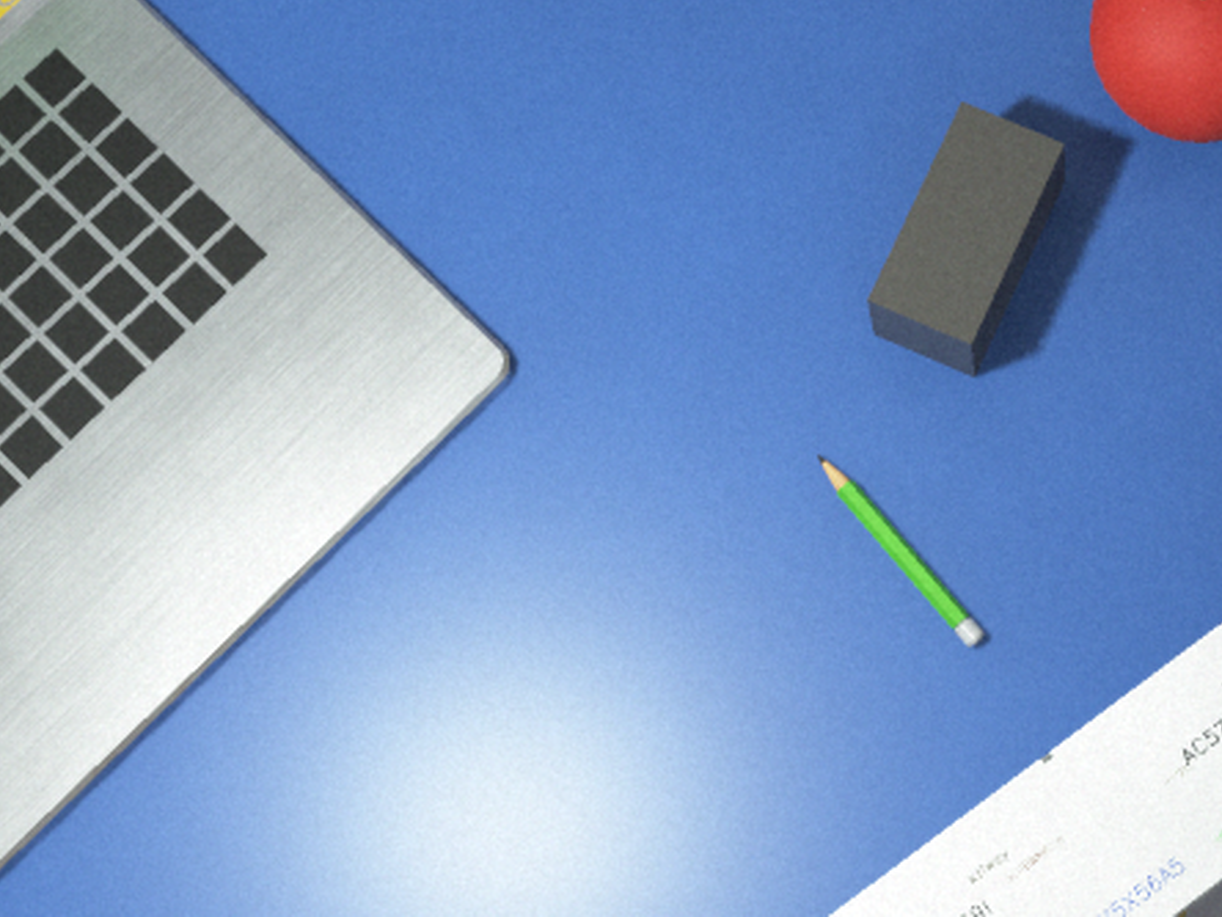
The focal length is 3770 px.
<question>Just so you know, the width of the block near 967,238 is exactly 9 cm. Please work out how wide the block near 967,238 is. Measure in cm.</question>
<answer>9 cm.</answer>
